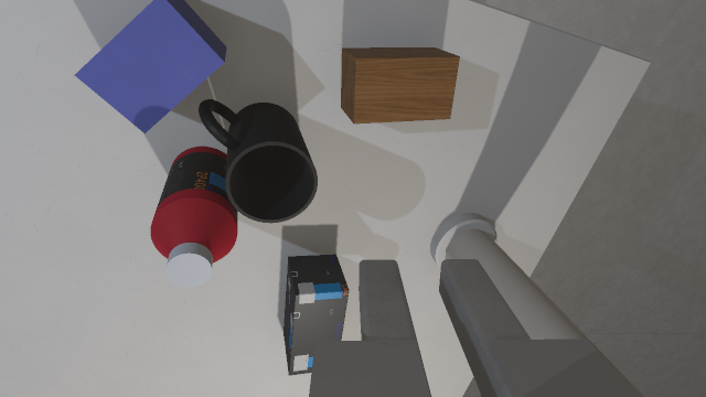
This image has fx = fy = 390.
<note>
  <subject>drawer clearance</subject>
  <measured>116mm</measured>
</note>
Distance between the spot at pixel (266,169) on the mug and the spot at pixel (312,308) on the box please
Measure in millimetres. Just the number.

161

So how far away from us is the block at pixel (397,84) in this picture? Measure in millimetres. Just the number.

353

